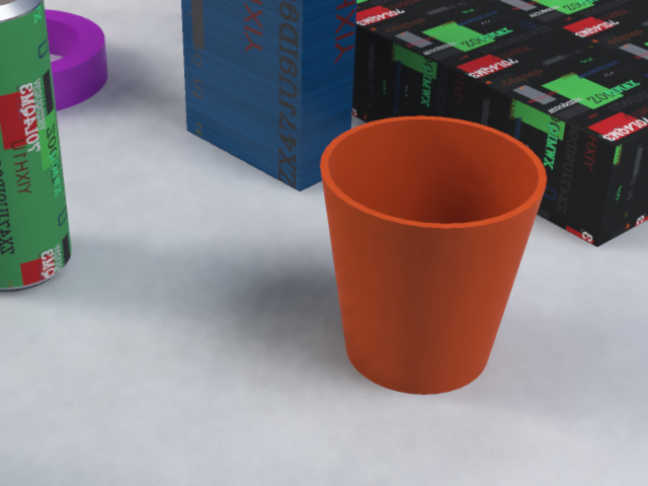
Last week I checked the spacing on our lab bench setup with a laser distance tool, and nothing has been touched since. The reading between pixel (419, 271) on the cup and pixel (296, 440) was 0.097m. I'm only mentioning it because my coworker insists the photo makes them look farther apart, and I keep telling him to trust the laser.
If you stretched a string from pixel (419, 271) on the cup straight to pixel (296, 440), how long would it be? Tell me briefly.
It's 0.097m, as stated.
